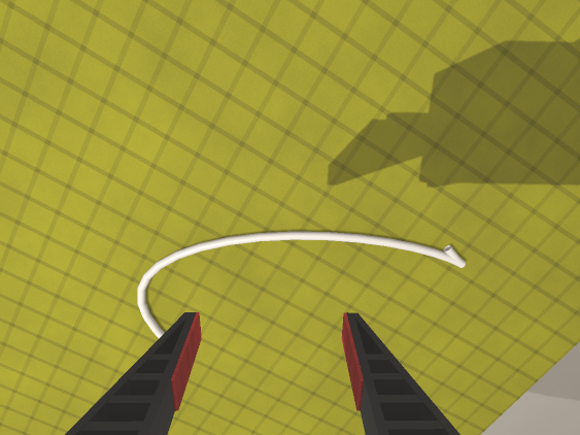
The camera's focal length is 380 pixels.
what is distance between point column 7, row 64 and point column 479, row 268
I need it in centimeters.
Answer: 29.1 cm
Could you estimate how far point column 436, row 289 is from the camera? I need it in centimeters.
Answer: 24.3 cm
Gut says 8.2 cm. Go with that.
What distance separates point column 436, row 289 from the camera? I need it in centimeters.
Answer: 24.3 cm
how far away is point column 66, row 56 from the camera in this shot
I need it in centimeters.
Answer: 20 cm
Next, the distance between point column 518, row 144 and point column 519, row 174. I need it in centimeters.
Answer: 1.7 cm
